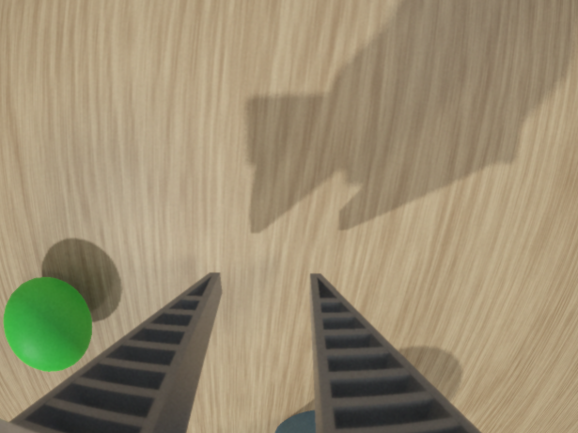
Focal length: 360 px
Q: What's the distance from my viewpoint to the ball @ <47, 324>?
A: 113mm
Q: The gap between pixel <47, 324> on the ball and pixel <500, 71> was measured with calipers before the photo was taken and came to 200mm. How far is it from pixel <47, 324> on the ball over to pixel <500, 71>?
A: 200mm
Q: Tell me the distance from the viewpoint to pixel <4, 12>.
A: 96mm
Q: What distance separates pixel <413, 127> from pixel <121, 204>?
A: 115mm
